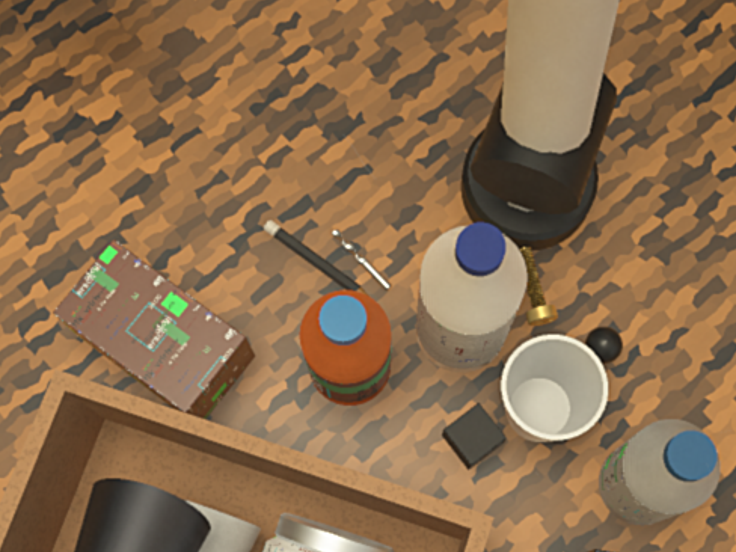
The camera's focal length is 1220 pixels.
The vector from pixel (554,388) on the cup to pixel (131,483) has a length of 329 mm.
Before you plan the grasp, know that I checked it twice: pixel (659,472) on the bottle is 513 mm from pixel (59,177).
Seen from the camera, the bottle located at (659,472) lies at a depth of 758 mm.
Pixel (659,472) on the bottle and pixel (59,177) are 513 mm apart.
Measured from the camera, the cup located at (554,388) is 910 mm away.
